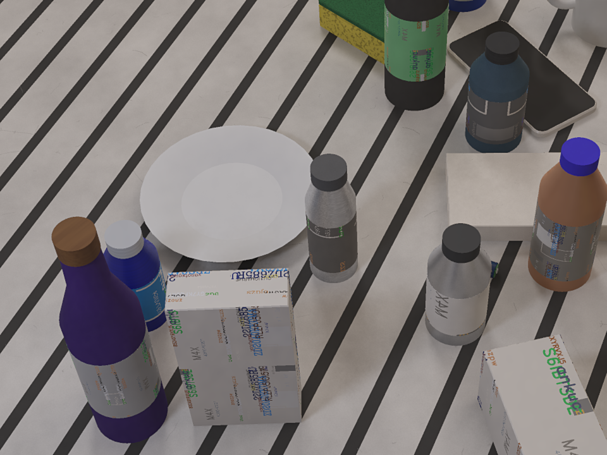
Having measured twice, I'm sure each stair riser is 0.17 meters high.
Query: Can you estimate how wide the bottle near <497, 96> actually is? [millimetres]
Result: Looks like 54 mm.
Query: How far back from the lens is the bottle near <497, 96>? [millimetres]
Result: Maybe 1062 mm.
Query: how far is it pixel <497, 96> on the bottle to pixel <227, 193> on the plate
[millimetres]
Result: About 264 mm apart.
